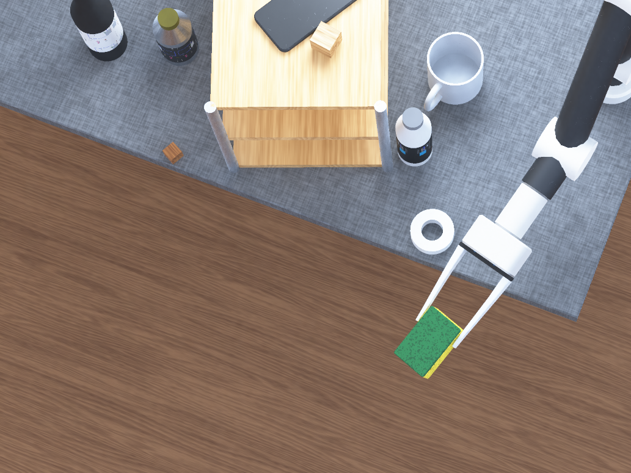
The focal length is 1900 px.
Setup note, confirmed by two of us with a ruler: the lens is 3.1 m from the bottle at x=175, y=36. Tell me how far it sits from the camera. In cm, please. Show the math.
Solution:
Depth = 310.0 cm (given)
So the depth is 310.0 cm.
